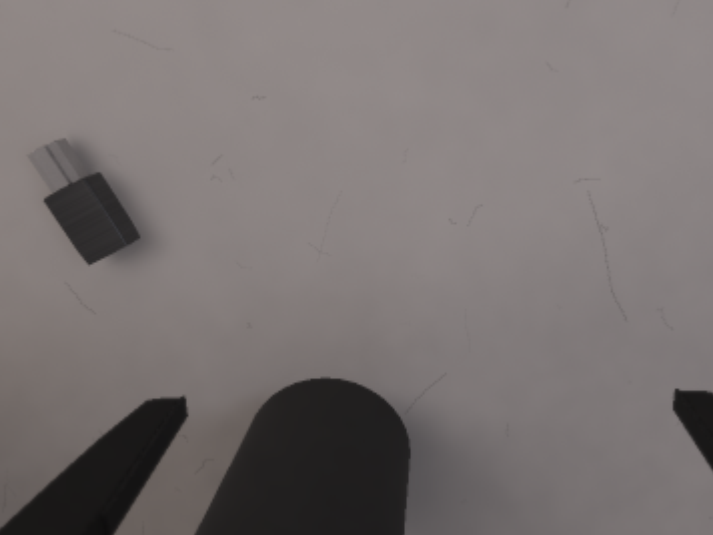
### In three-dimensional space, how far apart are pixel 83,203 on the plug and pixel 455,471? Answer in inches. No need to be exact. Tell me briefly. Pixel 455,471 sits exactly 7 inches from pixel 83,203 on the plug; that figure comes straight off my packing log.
From what you told me, 7 inches.

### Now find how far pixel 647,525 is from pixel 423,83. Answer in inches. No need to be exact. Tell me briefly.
Straight line: 8 inches.

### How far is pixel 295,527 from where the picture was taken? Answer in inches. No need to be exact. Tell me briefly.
8 inches.

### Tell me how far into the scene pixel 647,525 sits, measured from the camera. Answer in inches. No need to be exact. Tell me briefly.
11 inches from the camera.

